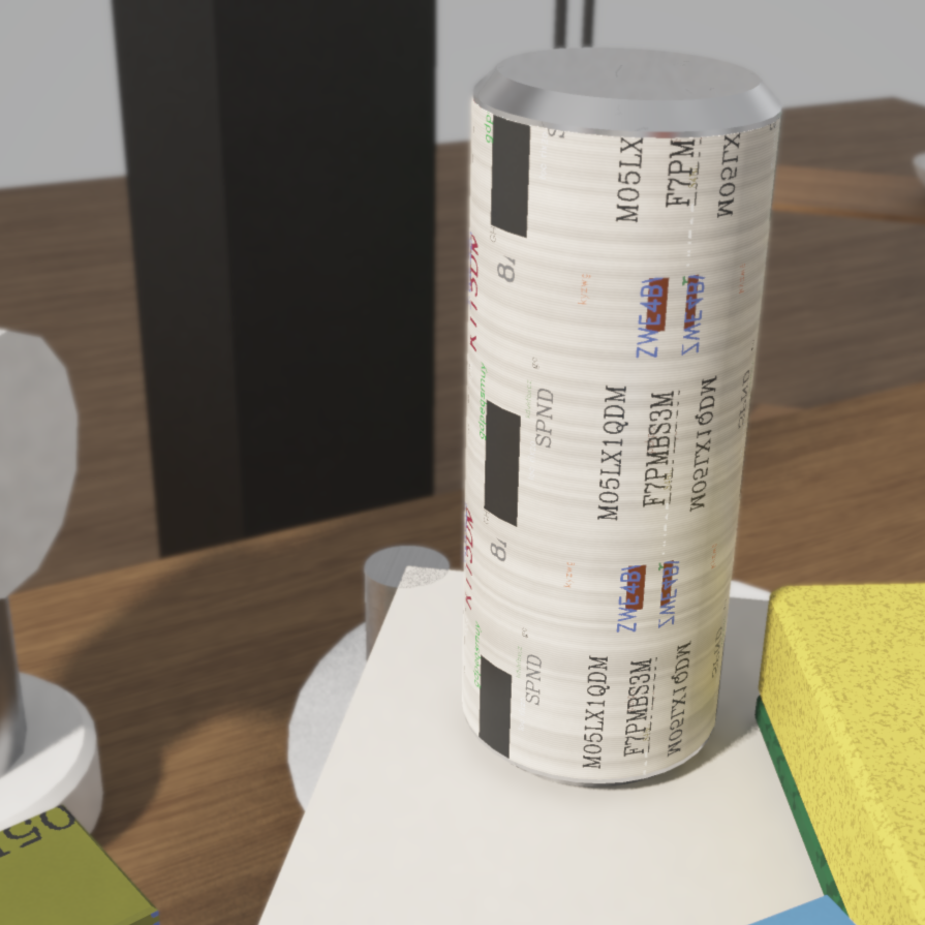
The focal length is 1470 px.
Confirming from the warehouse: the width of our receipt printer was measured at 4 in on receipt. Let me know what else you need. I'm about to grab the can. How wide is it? Looks like 2 in.
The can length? Around 5.4 in, longest side.
